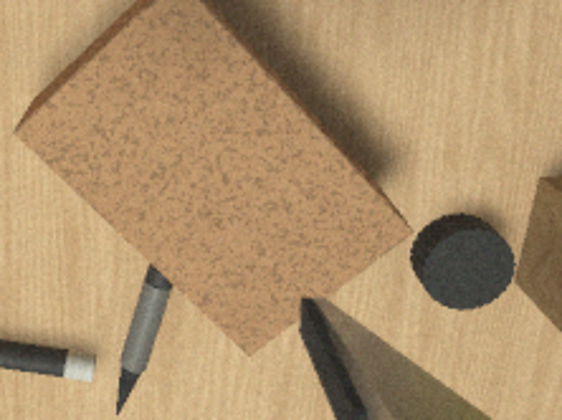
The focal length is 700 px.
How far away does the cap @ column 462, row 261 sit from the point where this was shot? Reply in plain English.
About 33.3 cm from the camera.
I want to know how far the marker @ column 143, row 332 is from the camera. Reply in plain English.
Depth: 32.7 cm.
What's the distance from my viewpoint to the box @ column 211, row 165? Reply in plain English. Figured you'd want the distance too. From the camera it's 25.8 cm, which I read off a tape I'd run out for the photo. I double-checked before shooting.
The depth is 25.8 cm.
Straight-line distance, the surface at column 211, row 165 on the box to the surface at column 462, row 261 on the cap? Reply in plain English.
12.8 cm
